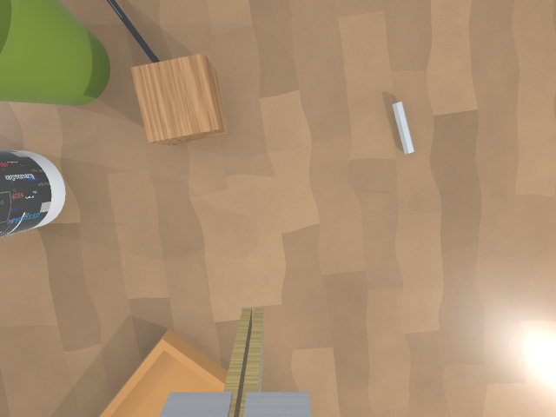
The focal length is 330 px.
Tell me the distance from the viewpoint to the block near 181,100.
Around 19.1 cm
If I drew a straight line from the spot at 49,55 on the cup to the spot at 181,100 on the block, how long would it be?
Around 6.4 cm
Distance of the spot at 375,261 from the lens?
Around 24.8 cm
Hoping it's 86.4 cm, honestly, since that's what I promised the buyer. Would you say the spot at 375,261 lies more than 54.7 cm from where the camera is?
No
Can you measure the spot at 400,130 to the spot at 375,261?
Around 9.5 cm
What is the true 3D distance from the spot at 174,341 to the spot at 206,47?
Around 21.2 cm
